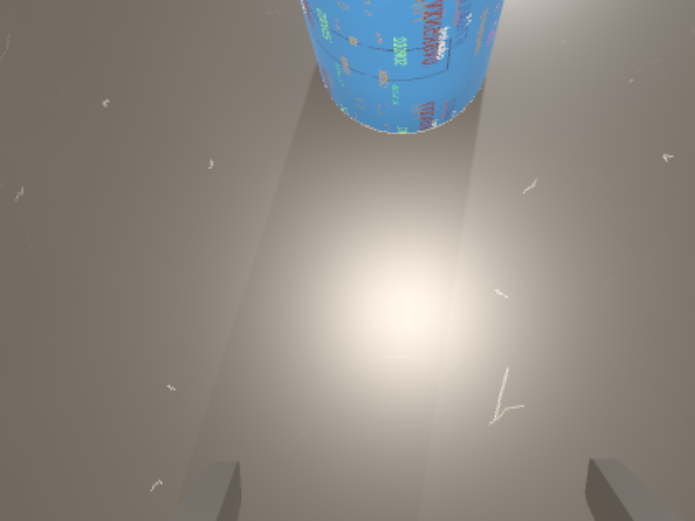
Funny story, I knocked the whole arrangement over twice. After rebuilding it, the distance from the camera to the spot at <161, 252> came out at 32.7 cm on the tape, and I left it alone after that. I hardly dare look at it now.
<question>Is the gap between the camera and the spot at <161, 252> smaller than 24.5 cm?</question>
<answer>no</answer>
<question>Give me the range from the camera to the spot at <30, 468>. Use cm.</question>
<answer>31.2</answer>
